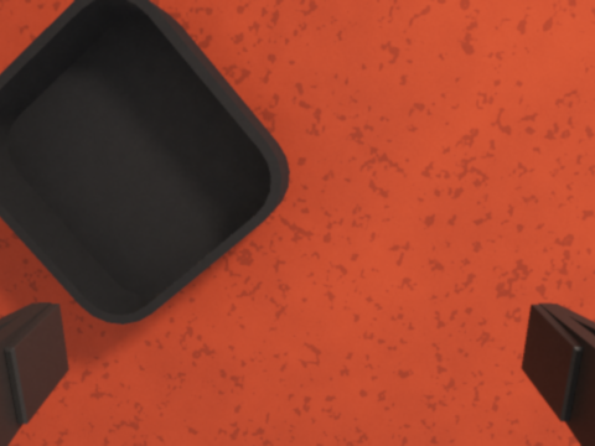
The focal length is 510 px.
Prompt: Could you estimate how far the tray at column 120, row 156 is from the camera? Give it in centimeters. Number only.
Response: 22.9

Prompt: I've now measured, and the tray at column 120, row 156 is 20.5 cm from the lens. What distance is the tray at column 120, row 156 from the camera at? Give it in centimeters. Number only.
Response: 20.5

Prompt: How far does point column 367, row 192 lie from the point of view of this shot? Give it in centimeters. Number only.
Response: 20.1

